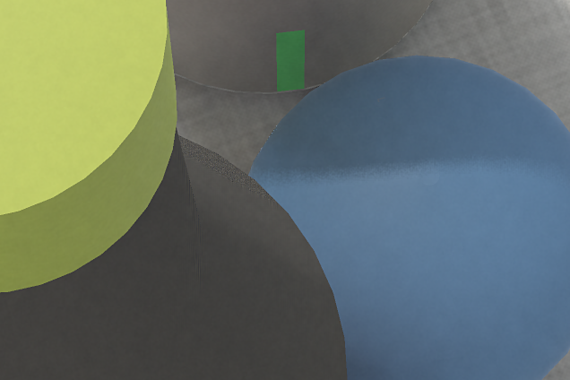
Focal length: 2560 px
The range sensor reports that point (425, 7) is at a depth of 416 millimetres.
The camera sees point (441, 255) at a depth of 353 millimetres.
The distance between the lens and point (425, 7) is 416 millimetres.
